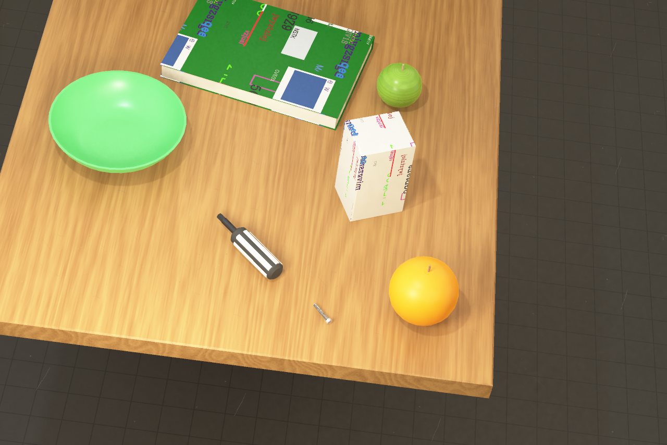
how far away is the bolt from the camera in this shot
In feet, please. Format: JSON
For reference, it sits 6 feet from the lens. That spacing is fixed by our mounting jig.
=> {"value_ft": 6}
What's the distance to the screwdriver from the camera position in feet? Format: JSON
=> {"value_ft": 6.1}
